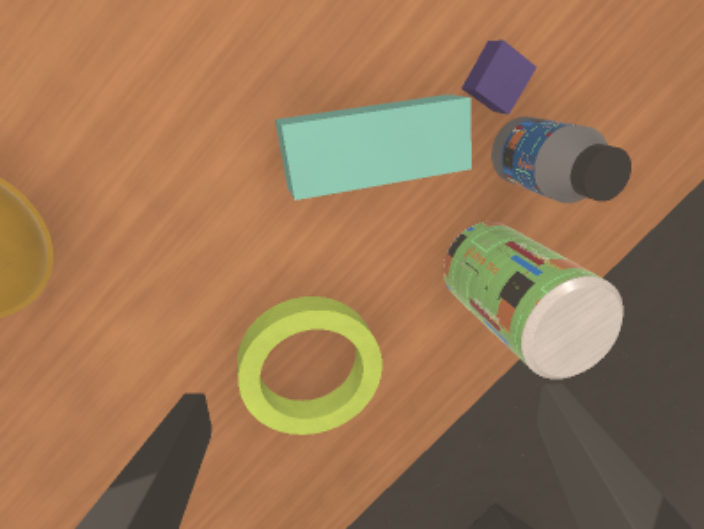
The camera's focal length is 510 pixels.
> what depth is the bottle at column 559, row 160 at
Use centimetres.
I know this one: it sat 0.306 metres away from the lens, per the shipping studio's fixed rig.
30.6
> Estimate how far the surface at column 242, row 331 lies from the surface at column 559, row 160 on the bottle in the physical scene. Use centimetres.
24.3
